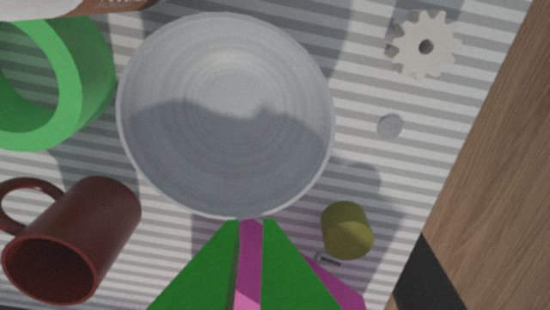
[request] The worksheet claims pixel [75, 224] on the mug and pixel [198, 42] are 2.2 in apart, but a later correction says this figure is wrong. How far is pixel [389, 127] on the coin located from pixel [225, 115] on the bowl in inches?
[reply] Approximately 5.3 in.
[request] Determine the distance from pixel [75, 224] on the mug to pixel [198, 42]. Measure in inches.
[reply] About 6.2 in.
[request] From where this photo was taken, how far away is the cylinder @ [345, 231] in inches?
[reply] Approximately 10.9 in.
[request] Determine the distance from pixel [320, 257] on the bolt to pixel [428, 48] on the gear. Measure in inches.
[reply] They're about 8.1 in apart.
